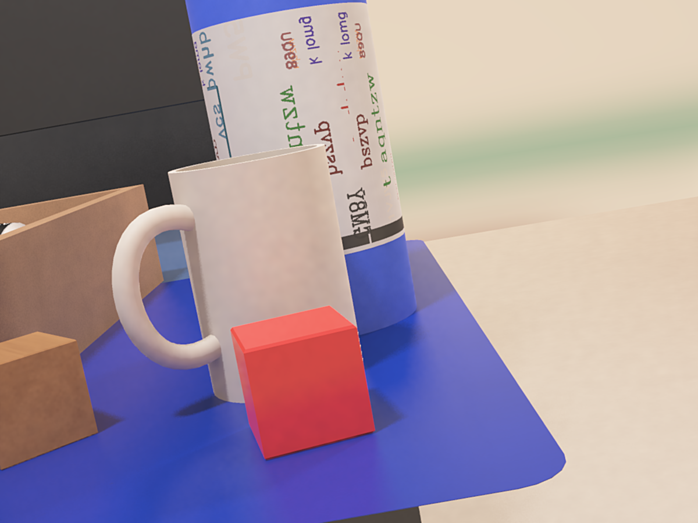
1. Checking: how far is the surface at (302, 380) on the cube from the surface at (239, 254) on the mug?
Looks like 7.2 cm.
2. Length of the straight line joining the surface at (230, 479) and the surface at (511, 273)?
I get 355.2 cm.
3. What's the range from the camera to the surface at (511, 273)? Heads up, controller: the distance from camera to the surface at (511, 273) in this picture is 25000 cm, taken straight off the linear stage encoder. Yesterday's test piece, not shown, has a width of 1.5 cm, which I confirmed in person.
Roughly 377.7 cm. The 25000 cm figure must have the wrong number or unit.
